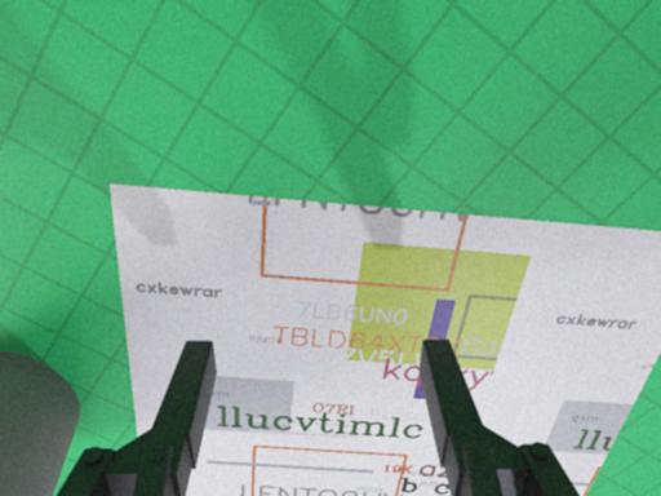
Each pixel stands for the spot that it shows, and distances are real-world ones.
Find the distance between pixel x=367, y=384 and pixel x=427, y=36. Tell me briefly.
That's roughly 136 mm.
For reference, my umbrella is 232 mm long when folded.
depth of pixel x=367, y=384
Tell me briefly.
Pixel x=367, y=384 sits about 229 mm away.
